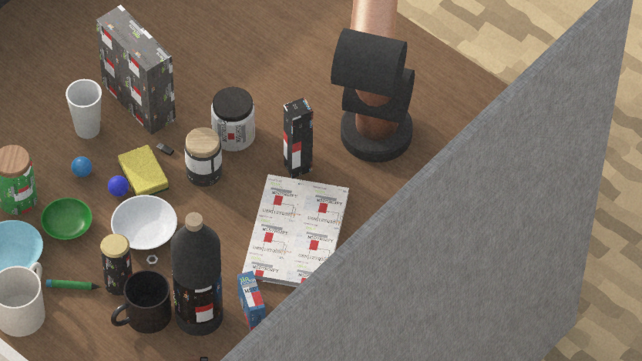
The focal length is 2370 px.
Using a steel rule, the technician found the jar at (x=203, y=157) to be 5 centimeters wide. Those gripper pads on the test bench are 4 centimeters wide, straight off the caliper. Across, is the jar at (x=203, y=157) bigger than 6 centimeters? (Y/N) N.
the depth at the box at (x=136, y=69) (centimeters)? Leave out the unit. 328
